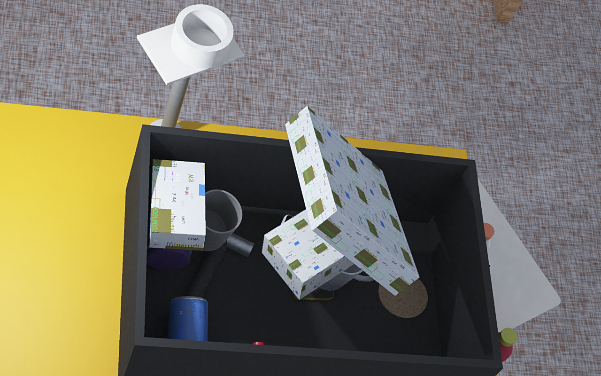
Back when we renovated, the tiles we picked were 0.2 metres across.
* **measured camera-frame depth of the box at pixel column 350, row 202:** 1.8 metres
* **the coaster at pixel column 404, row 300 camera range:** 2.2 metres
